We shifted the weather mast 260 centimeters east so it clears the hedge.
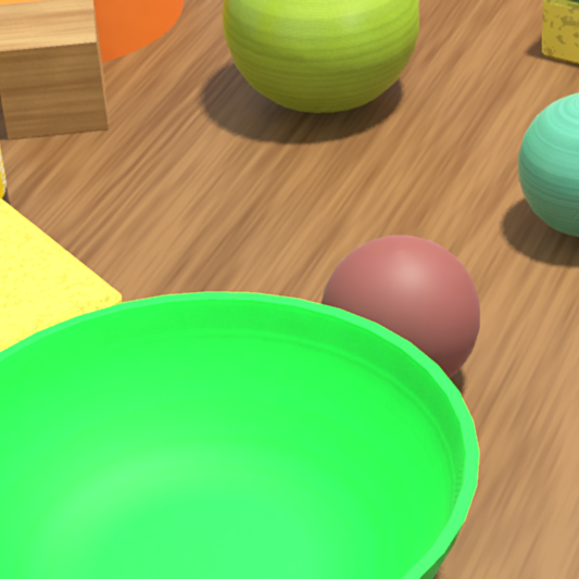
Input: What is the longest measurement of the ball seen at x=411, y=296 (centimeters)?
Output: ~3.9 centimeters
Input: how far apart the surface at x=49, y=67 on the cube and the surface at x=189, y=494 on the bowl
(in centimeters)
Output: ~19.6 centimeters
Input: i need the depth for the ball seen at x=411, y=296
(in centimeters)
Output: ~49.3 centimeters
